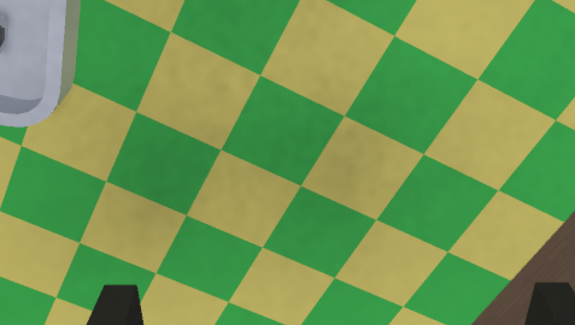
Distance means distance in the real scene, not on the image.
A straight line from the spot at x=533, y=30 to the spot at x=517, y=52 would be 0.4 inches long.
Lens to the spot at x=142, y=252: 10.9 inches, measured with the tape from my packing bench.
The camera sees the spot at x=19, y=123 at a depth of 9 inches.
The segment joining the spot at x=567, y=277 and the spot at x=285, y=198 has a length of 39.3 inches.
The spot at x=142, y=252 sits 10.9 inches from the camera.
